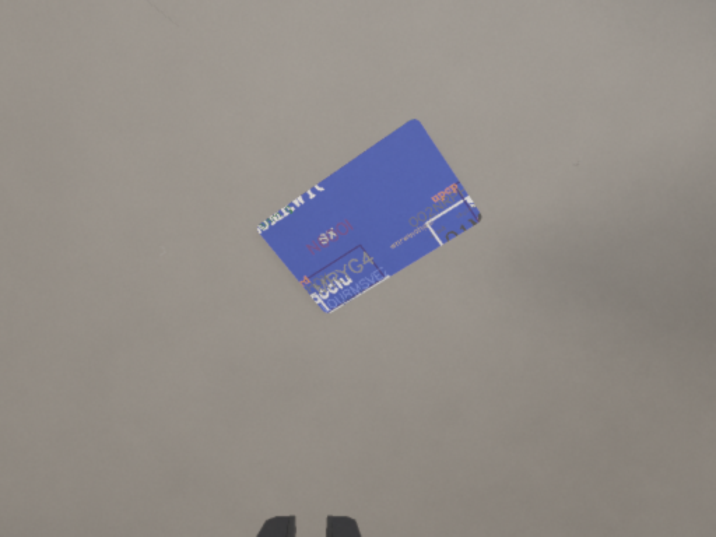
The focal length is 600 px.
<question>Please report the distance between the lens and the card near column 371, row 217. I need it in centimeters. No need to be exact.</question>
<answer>About 26 centimetres.</answer>
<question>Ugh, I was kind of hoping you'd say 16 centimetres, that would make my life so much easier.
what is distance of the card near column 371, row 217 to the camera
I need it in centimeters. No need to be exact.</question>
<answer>About 26 centimetres.</answer>
